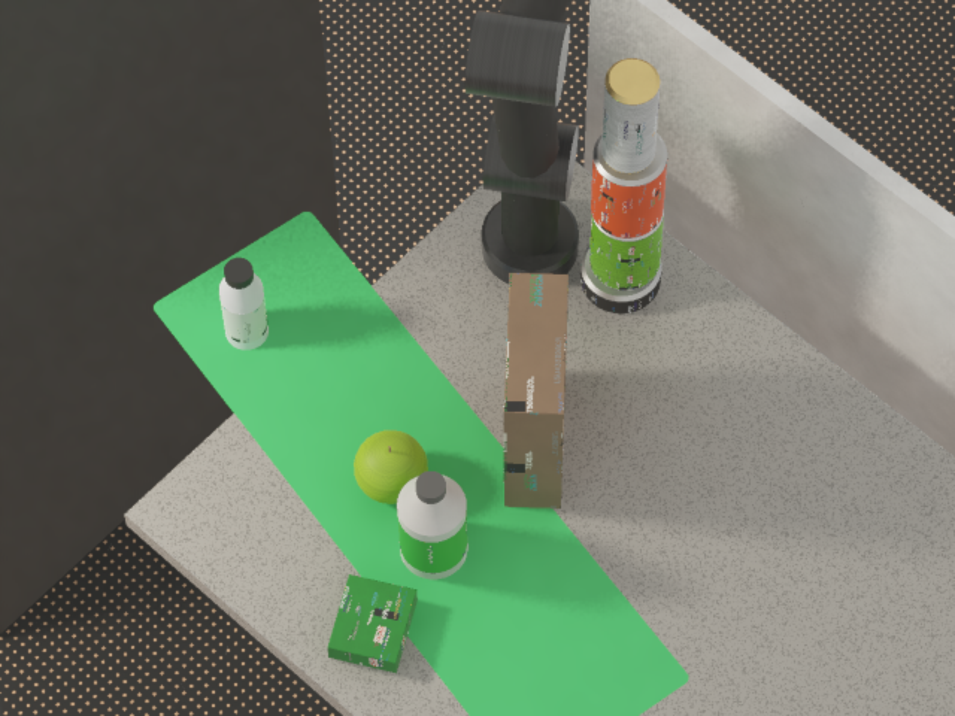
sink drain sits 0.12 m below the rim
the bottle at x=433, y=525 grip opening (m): 0.07
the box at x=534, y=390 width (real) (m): 0.06
